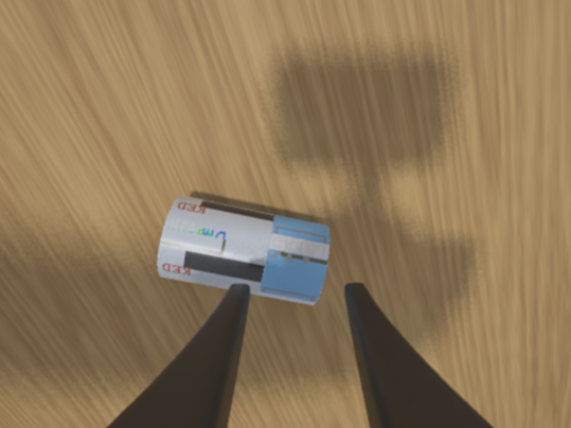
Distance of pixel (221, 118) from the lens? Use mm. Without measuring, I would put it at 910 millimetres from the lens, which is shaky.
Measured from the camera, pixel (221, 118) is 135 millimetres away.

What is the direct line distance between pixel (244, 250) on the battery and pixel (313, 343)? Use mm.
Taking depth into account, pixel (244, 250) on the battery and pixel (313, 343) are 87 millimetres apart.

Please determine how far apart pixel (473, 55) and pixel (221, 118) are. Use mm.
A string stretched from pixel (473, 55) to pixel (221, 118) would measure 97 millimetres.

